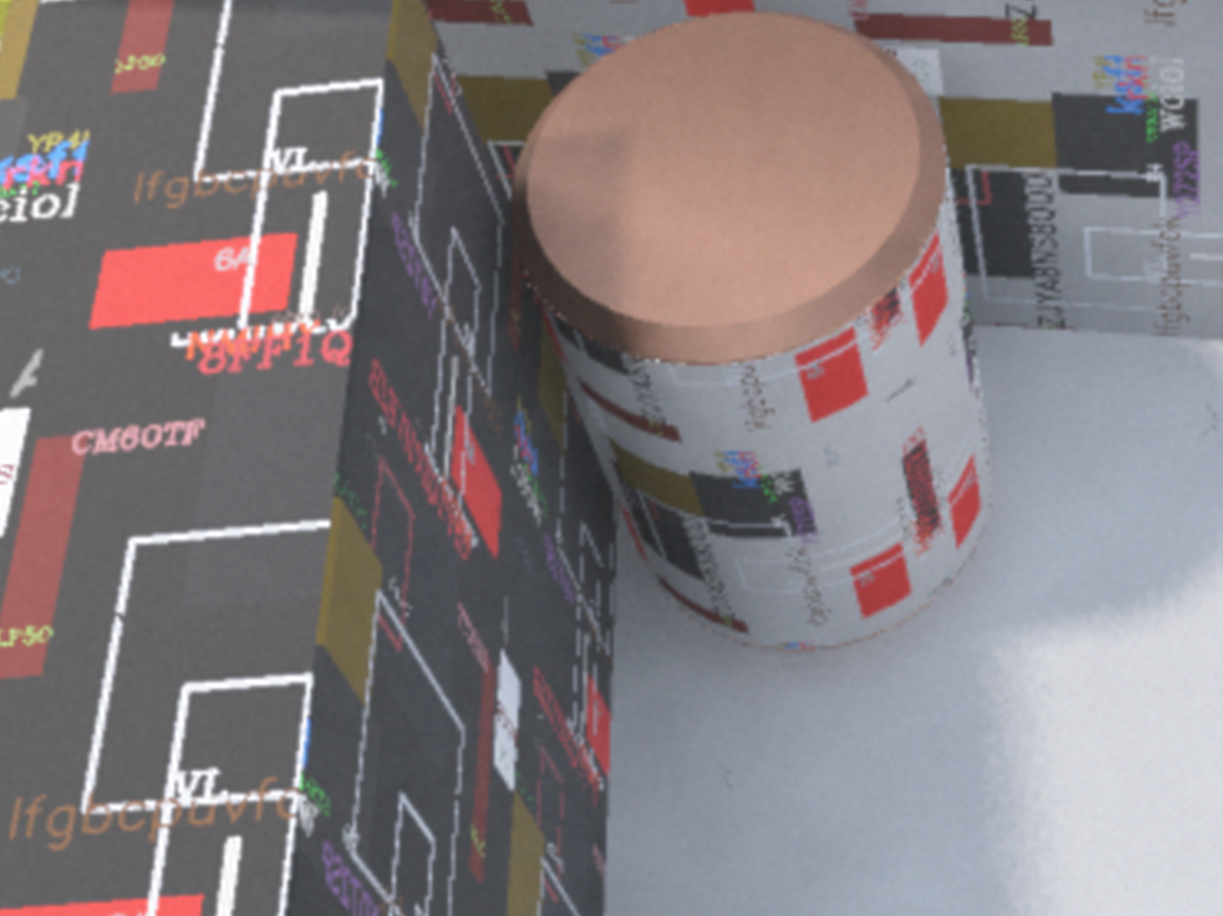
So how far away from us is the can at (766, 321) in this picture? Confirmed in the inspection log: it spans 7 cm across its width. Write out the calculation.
True size = 7.0 cm (given)
Edges: (561, 362), (966, 302)
Size in pixels = √((966 − 561)² + (362 − 302)²) = 409 px
Focal length ≈ 2310 px
Depth = focal length × true size / size in pixels = 2310 × 7.0 / 409 = 39.5 cm
